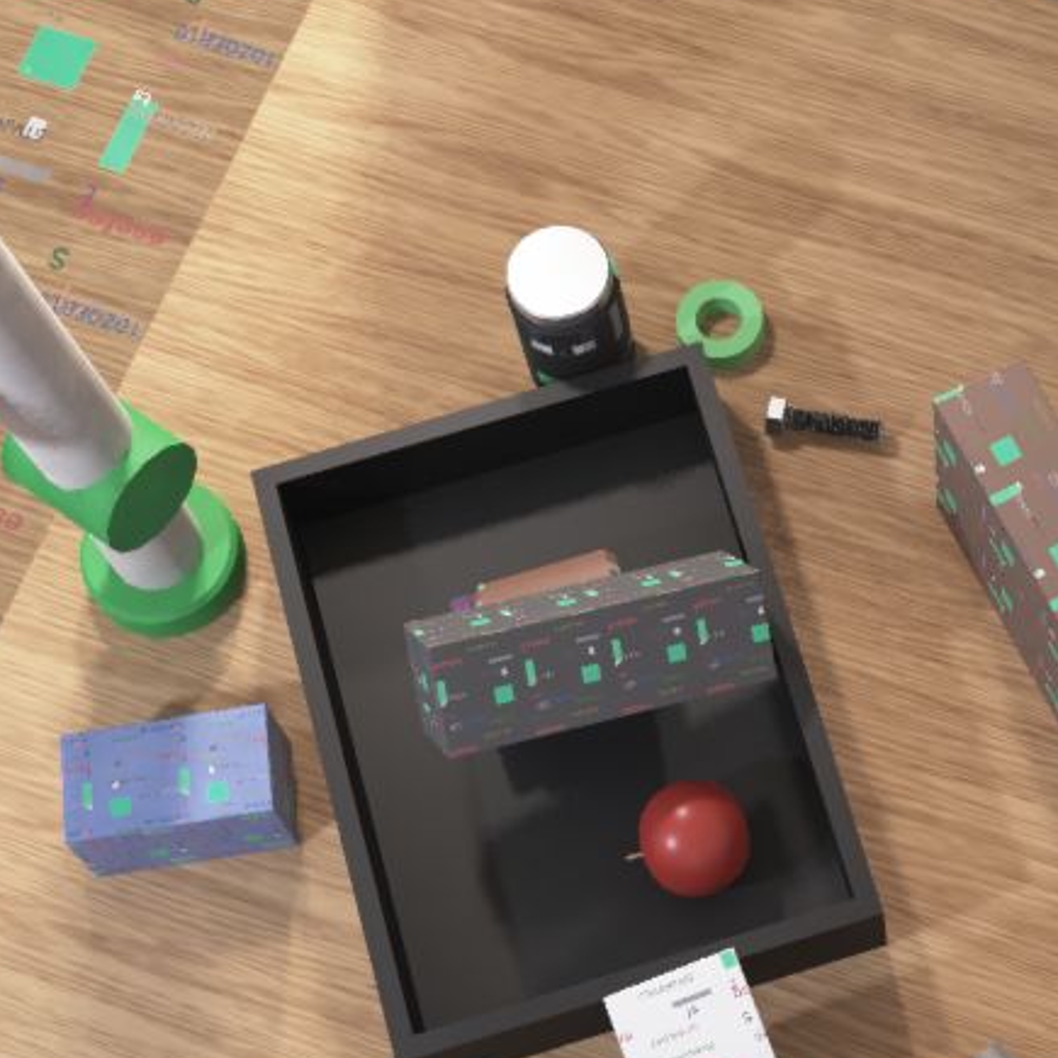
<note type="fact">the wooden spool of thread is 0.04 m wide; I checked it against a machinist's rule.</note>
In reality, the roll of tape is 0.06 m wide.
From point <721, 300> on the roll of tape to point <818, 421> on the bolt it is 0.11 m.
